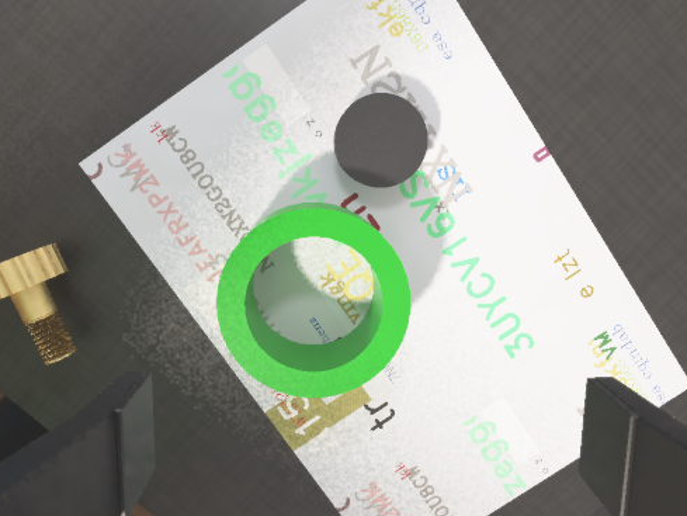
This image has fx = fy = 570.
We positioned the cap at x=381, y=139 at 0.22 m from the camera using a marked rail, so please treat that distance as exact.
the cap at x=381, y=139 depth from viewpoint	0.22 m
